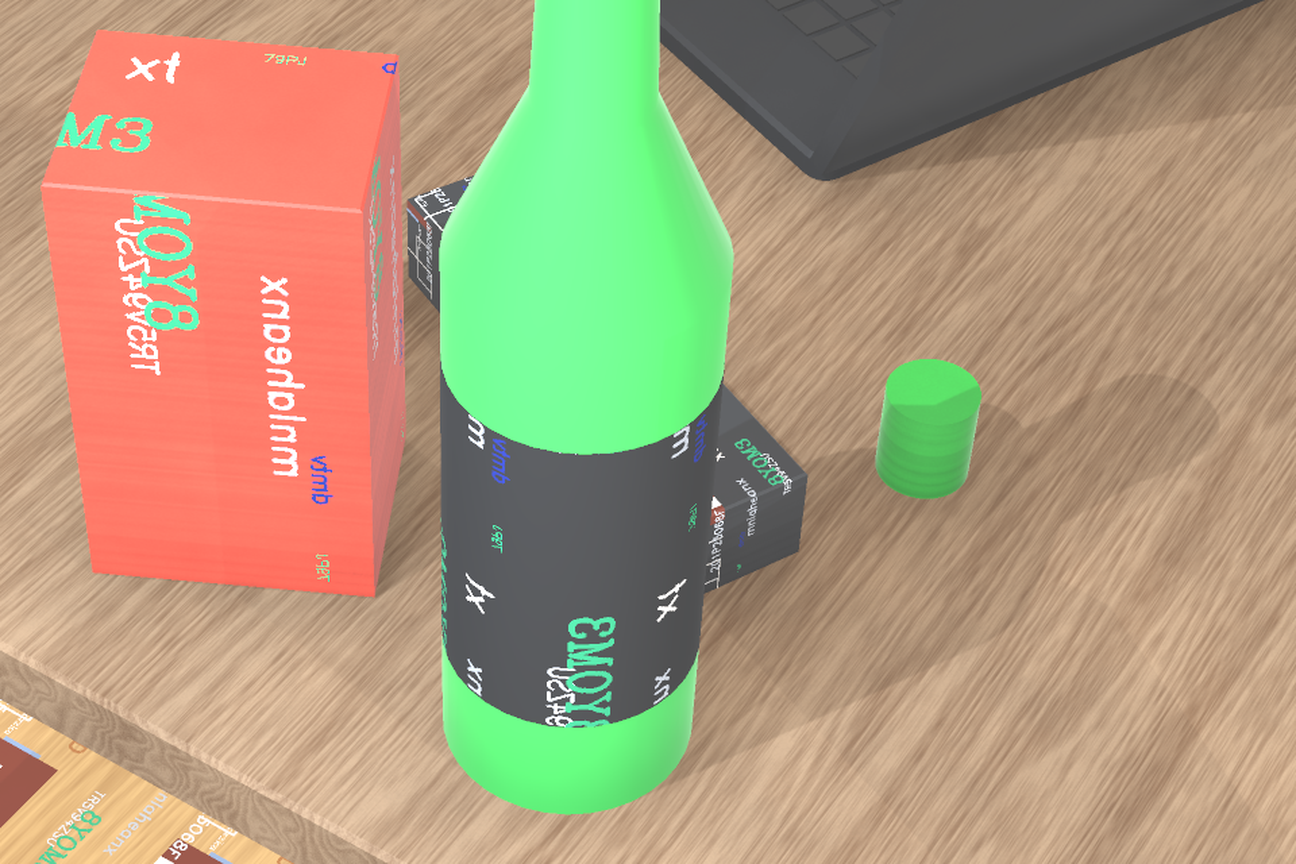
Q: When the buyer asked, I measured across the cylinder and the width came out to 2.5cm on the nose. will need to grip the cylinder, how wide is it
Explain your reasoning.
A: Physical size ≈ 2.5 cm (your figure)
Answer: 2.5 cm
